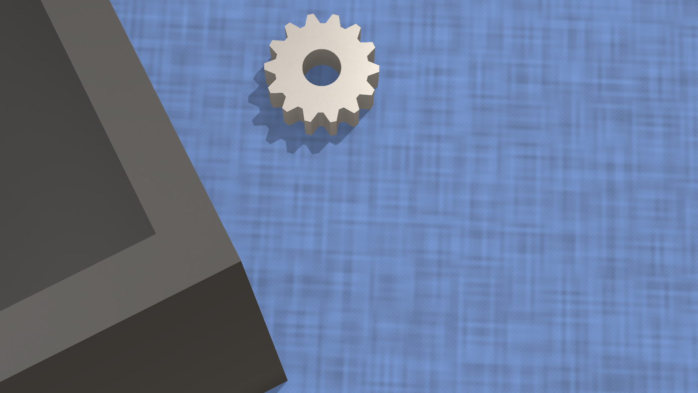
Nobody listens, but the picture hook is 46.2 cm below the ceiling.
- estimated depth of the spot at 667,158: 46.1 cm
